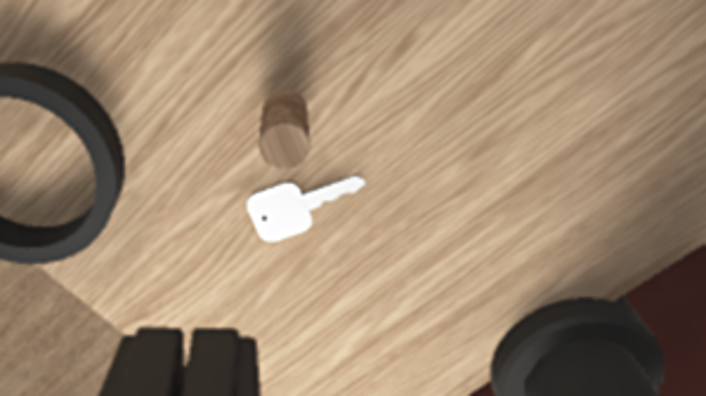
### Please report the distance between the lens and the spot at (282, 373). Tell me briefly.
Close to 0.426 metres.

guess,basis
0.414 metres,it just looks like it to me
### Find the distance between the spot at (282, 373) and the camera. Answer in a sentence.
The camera is 0.426 metres from the spot at (282, 373).

